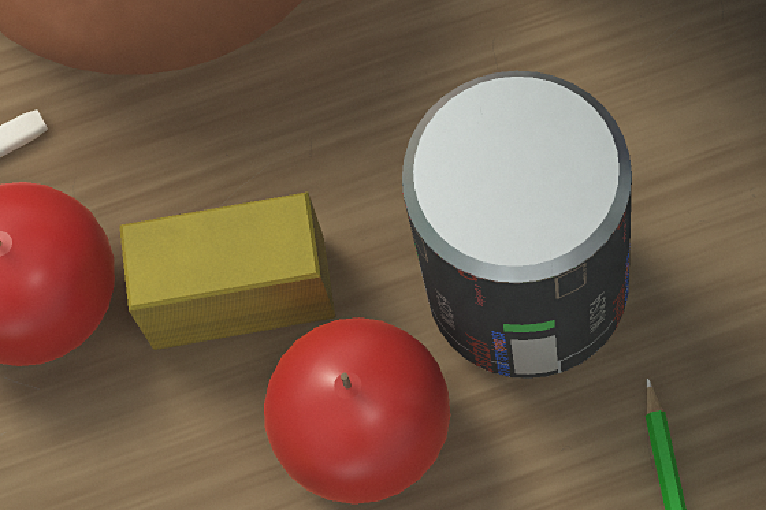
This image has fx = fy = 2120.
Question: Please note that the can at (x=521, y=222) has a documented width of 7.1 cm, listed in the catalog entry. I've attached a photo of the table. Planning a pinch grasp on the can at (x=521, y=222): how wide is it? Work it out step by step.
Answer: True size: about 7.1 cm (given)
Answer: 7.1 cm
